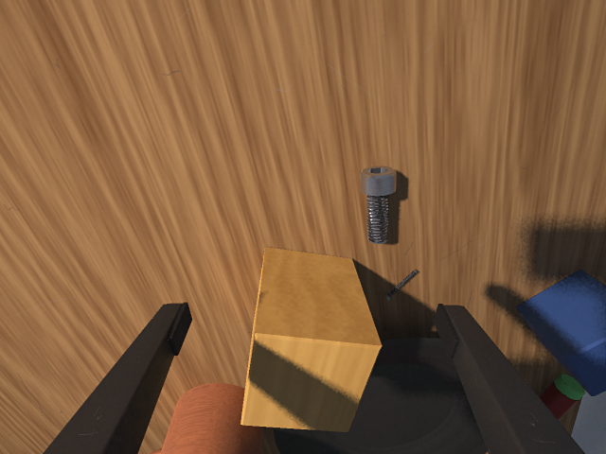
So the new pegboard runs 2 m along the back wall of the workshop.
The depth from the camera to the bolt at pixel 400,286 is 0.21 m.
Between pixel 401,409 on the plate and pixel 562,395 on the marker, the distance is 0.12 m.
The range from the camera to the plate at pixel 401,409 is 0.26 m.
